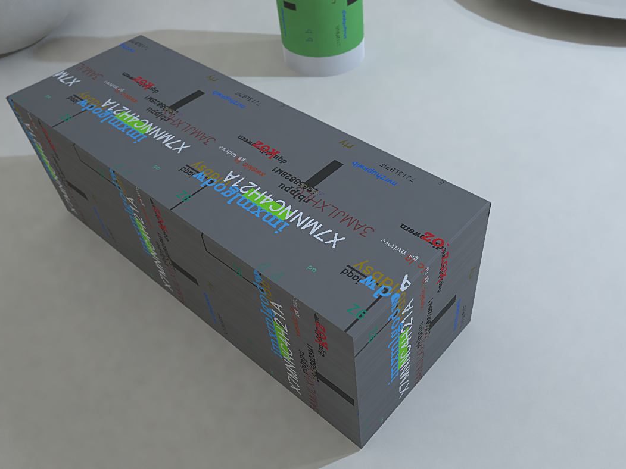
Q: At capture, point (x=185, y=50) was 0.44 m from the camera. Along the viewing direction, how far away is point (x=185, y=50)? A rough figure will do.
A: 0.44 m
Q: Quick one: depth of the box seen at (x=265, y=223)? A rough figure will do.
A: 0.2 m
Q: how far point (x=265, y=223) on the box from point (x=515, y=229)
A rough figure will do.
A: 0.14 m
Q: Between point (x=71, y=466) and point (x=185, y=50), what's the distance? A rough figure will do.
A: 0.32 m
